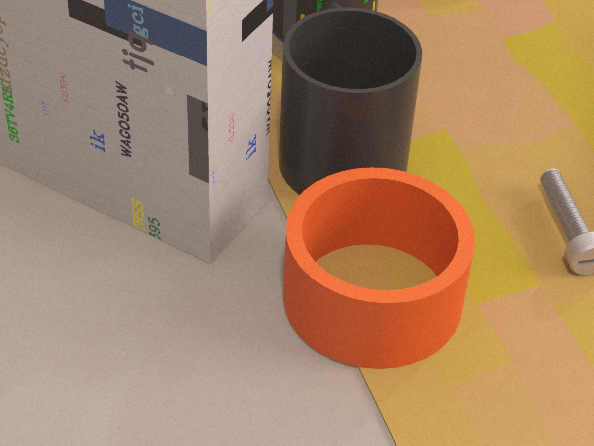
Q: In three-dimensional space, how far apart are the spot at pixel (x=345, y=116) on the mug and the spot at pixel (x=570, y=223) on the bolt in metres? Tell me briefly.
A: It's about 0.133 m.
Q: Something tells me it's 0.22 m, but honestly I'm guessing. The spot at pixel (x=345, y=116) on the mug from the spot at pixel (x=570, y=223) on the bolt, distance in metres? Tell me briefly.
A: Estimated: 0.133 m.
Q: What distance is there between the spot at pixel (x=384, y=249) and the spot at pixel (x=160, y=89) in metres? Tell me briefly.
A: I'd say 0.154 m.
